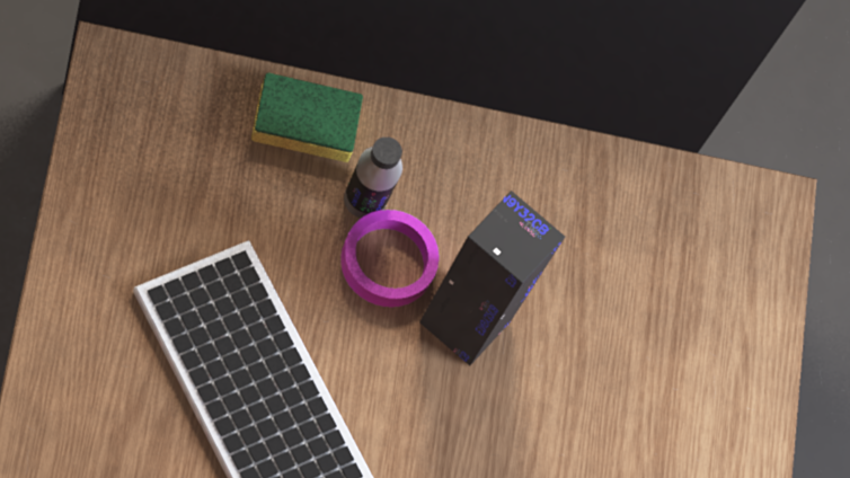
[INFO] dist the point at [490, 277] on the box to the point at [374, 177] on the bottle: 0.2 meters
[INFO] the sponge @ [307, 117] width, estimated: 0.07 meters
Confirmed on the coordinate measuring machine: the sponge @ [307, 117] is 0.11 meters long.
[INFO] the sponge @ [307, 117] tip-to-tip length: 0.11 meters
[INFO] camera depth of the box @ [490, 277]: 2.69 meters
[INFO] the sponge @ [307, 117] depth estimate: 2.91 meters
